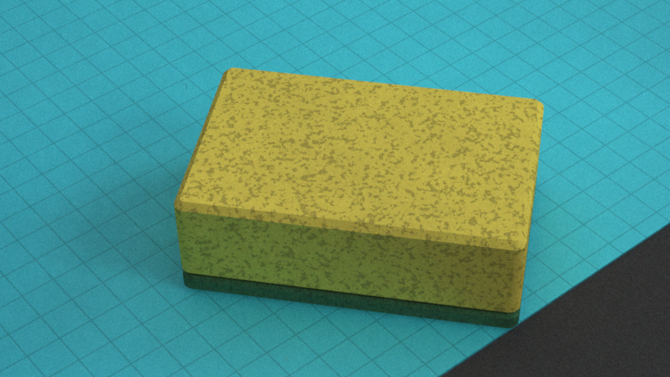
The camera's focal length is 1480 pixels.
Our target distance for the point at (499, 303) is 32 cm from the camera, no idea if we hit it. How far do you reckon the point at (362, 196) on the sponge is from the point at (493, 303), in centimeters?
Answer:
About 5 cm
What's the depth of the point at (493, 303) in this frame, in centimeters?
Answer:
About 43.3 cm
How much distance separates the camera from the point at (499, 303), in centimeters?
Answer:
About 43.2 cm
